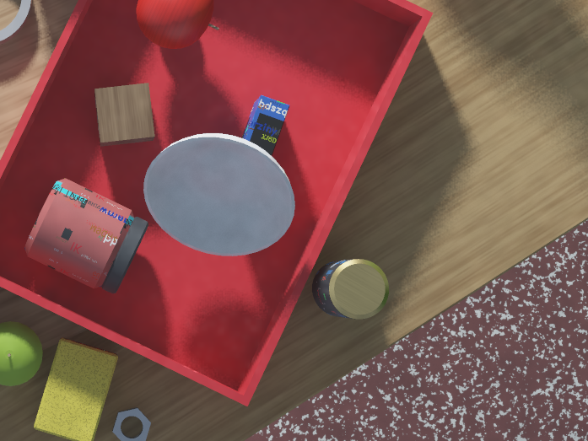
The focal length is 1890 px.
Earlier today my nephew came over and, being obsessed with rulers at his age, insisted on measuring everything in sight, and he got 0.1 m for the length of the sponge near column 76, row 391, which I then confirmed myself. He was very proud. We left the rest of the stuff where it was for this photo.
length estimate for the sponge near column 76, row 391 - 0.1 m.
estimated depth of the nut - 2 m.
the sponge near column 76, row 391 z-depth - 2 m.
